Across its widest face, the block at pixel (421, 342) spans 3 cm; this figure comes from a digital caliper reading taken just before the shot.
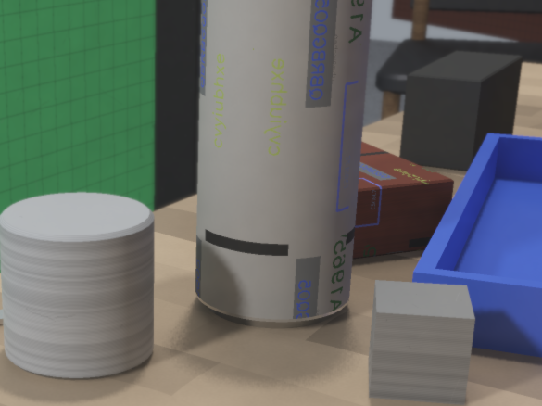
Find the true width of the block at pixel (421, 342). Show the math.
Physical size = 3.0 cm (given)
Answer: 3.0 cm
